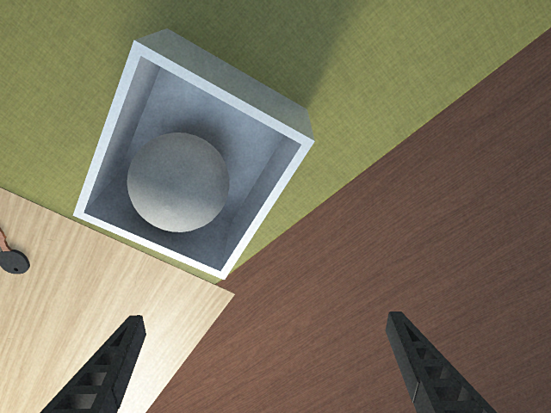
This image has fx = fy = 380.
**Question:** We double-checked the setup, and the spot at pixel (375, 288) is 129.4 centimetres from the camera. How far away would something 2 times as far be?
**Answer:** 258.8 centimetres

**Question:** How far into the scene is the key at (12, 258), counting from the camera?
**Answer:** 34.6 centimetres

